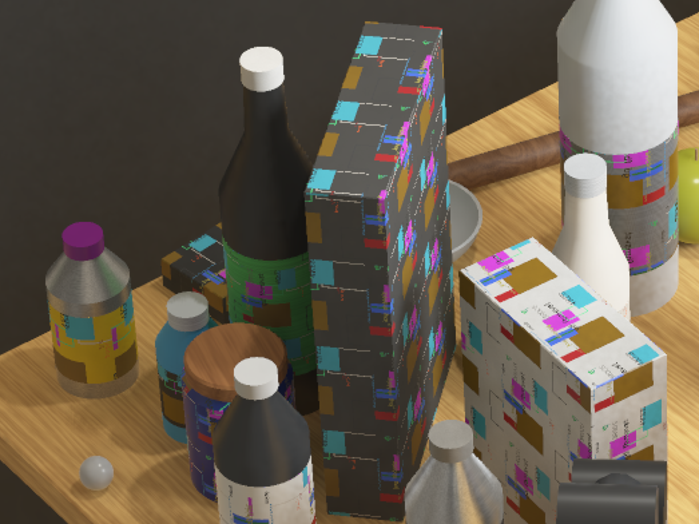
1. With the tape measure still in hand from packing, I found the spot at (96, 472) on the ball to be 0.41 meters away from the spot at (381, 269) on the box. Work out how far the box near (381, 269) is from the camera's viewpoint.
Around 4.15 meters
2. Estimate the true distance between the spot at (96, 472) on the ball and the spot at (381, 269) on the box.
0.41 meters
